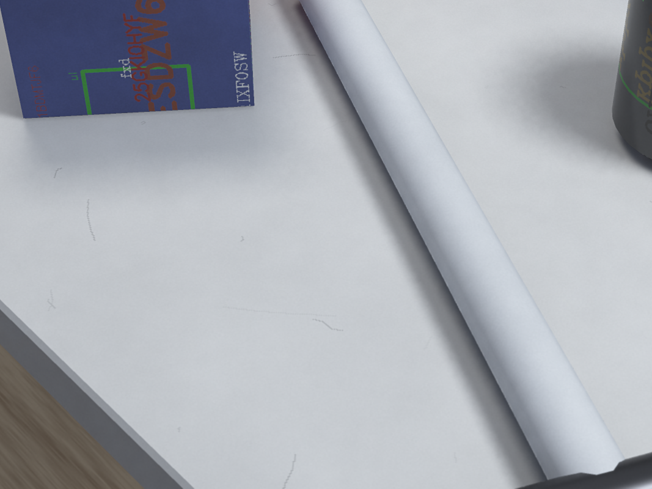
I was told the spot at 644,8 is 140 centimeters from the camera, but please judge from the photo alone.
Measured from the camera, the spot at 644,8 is 54.1 centimeters away.
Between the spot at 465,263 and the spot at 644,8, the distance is 12.5 centimeters.
